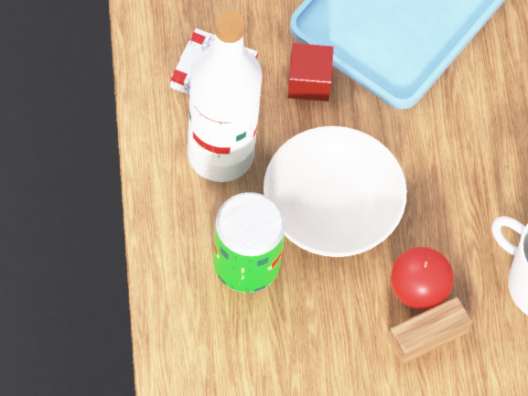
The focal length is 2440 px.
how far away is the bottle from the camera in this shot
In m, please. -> 2.58 m.
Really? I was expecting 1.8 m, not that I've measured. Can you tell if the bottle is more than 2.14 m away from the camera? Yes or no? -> Yes.
